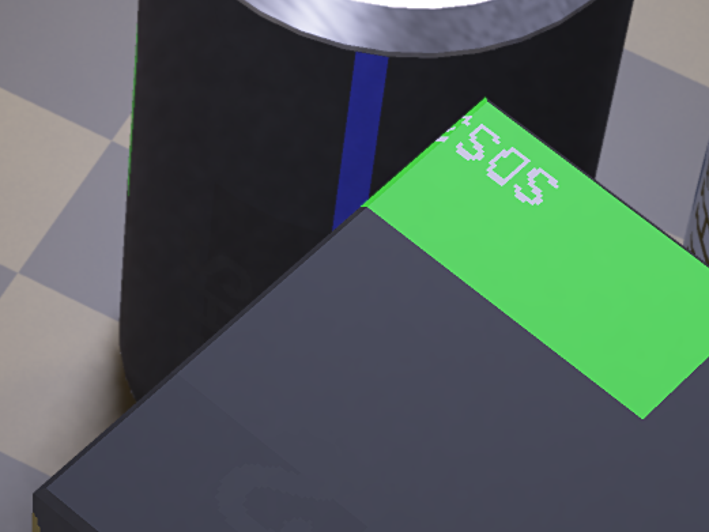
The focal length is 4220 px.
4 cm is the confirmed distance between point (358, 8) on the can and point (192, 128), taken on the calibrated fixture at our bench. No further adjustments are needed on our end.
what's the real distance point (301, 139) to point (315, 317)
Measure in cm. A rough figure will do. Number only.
15
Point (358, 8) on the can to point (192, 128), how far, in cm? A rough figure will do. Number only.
4
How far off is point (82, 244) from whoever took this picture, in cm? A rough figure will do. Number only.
61
